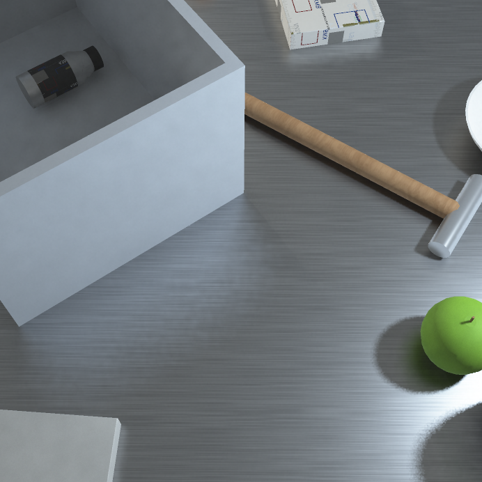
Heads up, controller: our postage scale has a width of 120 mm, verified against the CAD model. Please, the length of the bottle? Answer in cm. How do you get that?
Depth ≈ 91.3 cm
Opposite edges: (23, 93), (99, 55)
Size in pixels = √((99 − 23)² + (93 − 55)²) = 85 px
Focal length ≈ 720 px
True size = depth × size in pixels / focal length = 91.3 × 85 / 720 = 10.8 cm
